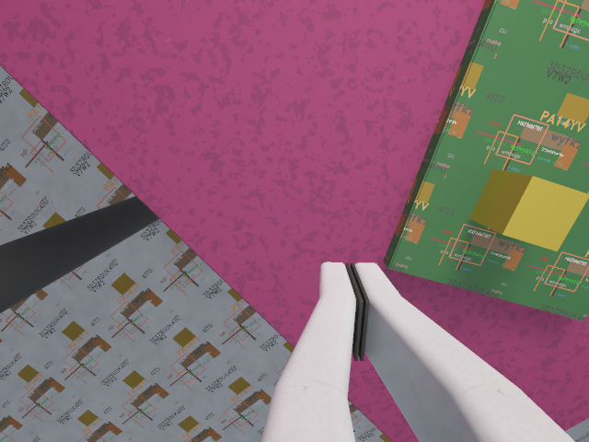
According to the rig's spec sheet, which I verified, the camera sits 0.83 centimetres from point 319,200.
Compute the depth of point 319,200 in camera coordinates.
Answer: It looks closer to 21.2 centimetres, so I'd double-check that 0.83 centimetres.
